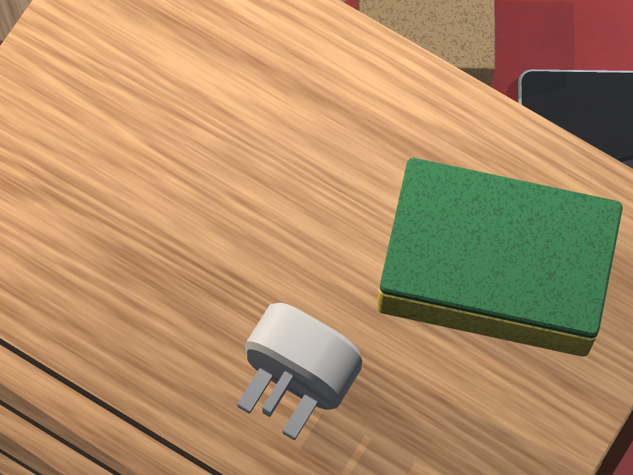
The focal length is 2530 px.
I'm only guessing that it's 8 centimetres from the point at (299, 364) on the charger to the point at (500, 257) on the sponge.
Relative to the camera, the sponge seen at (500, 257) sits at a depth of 106 centimetres.
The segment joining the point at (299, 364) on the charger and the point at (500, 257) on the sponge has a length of 10 centimetres.
